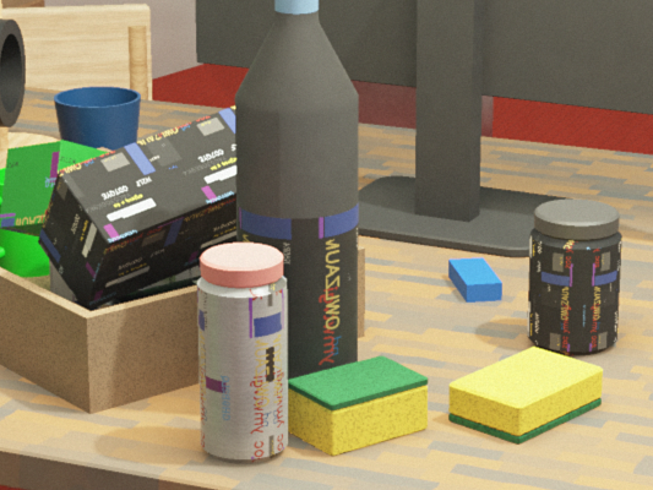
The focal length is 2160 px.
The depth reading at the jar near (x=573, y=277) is 5.5 ft.
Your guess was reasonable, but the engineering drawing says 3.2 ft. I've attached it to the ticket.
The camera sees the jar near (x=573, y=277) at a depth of 3.2 ft.
